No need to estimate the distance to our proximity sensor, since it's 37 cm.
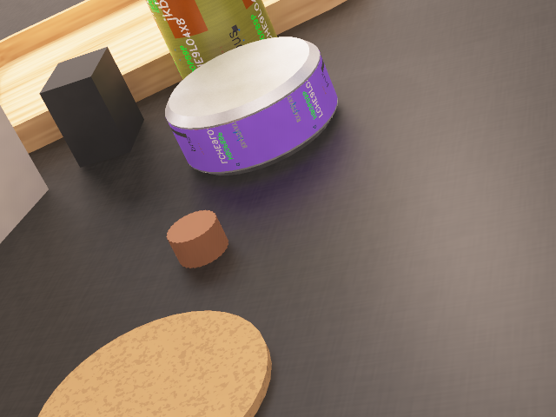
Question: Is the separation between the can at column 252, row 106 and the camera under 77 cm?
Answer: yes

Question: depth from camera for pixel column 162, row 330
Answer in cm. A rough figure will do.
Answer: 44

